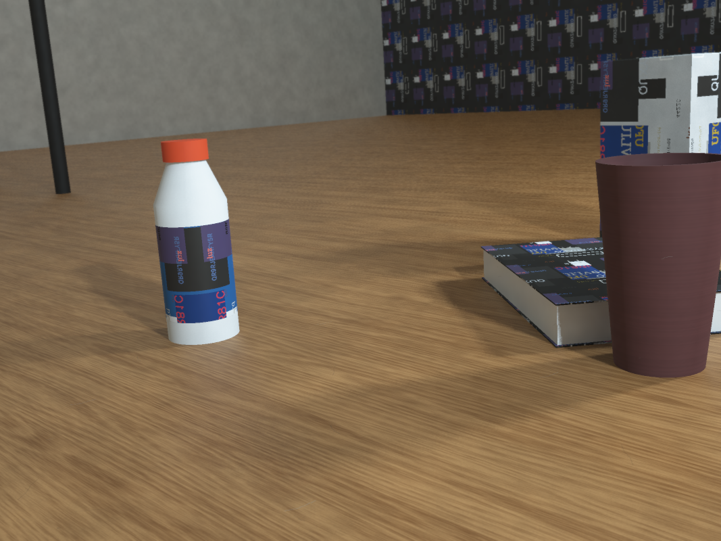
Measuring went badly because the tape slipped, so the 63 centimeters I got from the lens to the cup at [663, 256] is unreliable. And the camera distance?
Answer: about 40.8 centimeters
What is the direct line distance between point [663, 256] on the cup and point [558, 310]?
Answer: about 8.8 centimeters
